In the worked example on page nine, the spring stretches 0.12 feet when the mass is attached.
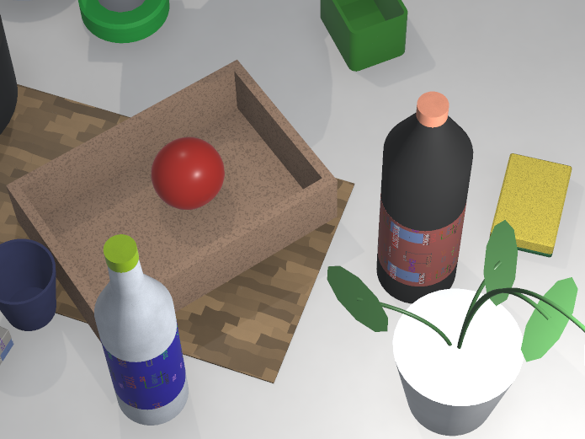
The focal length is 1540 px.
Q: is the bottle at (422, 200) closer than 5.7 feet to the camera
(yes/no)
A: yes
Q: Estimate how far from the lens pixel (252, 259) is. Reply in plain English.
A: Pixel (252, 259) sits about 5.5 feet away.
